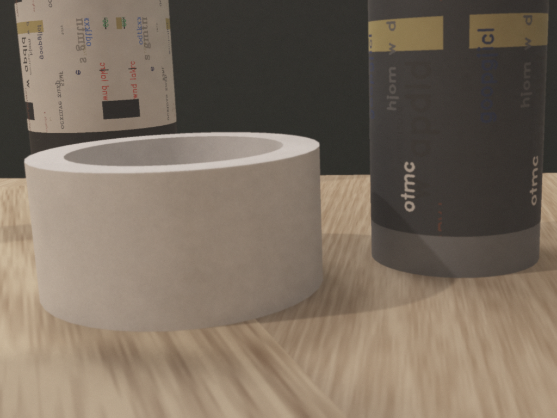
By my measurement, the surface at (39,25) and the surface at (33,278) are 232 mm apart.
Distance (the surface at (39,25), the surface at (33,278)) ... 232 mm
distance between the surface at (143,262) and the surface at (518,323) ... 142 mm
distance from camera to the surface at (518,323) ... 279 mm
